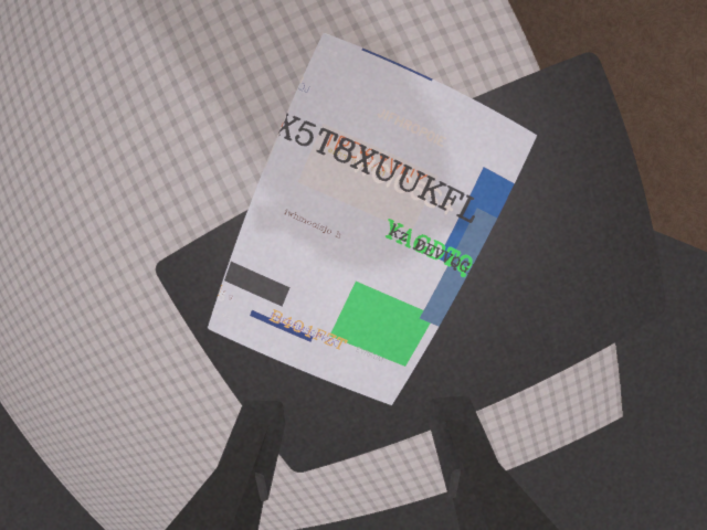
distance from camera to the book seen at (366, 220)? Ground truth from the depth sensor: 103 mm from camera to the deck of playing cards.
265 mm.
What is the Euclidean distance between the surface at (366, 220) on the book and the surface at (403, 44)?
133 mm.
